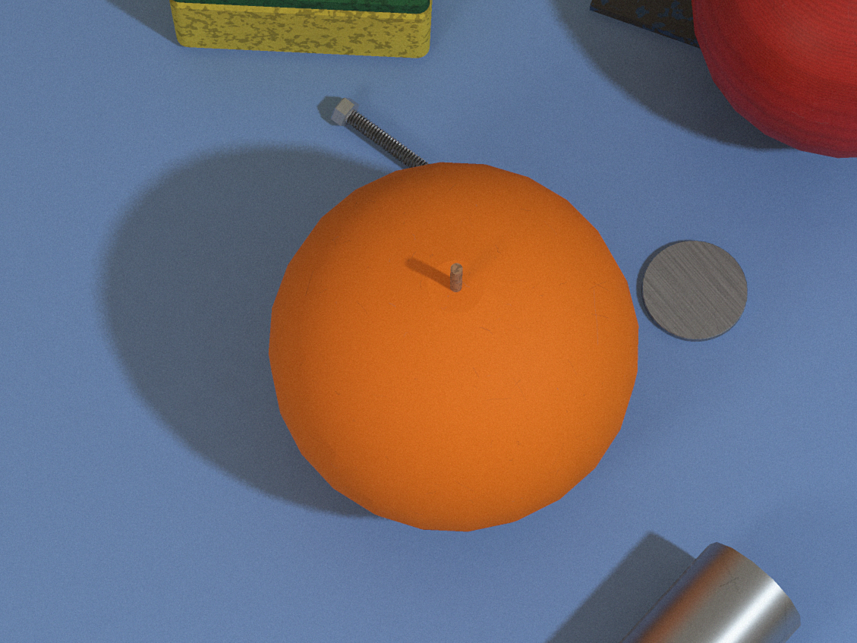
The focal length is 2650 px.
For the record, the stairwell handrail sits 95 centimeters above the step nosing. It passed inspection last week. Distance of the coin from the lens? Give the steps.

Physical size ≈ 2.5 cm
Edges: (641, 291), (747, 291)
Size in pixels = 747 - 641 = 106 px
Depth = focal length * physical size / size in pixels = 2650 * 2.5 / 106 = 62.5 cm
